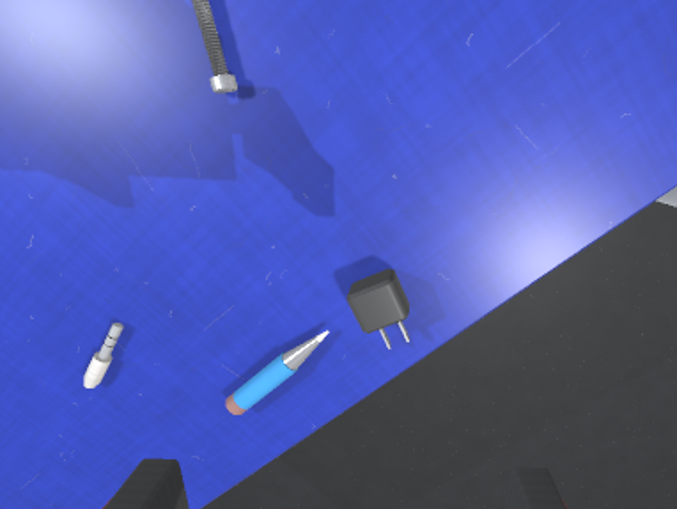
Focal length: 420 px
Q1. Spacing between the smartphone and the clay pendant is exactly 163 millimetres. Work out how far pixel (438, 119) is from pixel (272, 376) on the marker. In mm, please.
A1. ~186 millimetres

